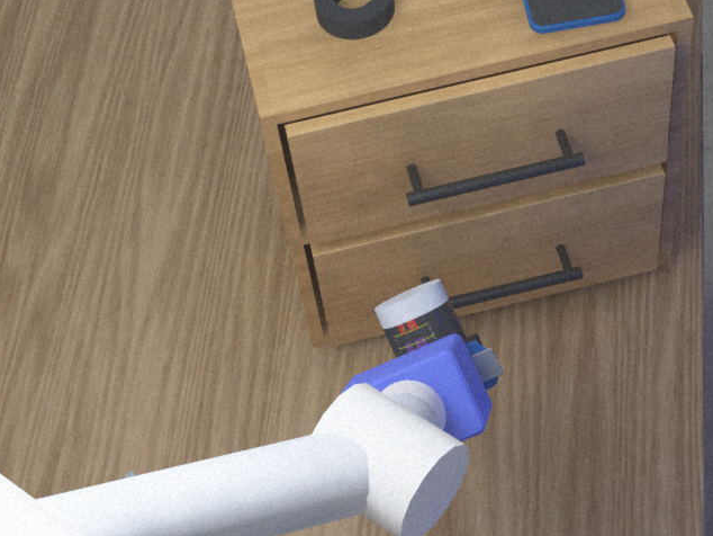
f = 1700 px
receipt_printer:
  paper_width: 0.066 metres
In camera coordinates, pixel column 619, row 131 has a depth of 1.34 metres.
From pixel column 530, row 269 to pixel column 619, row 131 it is 0.18 metres.
